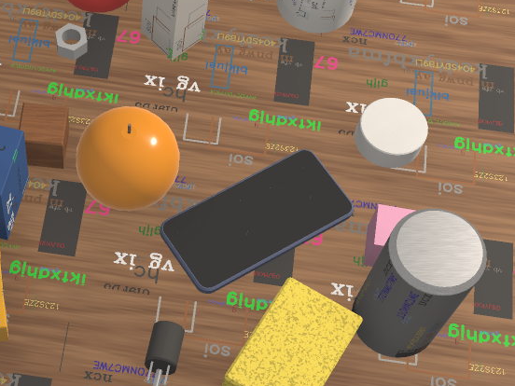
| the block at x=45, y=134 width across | 3.4 cm. |
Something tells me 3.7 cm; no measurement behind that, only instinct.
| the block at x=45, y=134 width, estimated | 3.4 cm. |
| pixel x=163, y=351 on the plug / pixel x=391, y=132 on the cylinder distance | 27.5 cm. |
